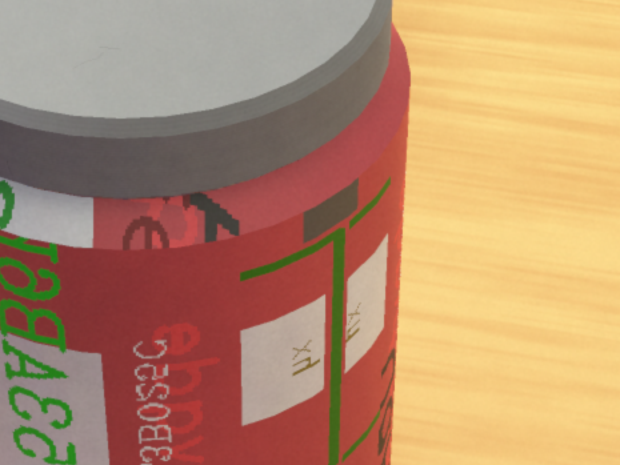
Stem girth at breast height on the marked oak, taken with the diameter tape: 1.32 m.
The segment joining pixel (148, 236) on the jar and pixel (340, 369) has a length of 0.05 m.
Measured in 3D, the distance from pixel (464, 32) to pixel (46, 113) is 0.27 m.
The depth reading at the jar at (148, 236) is 0.3 m.
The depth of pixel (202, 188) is 0.3 m.
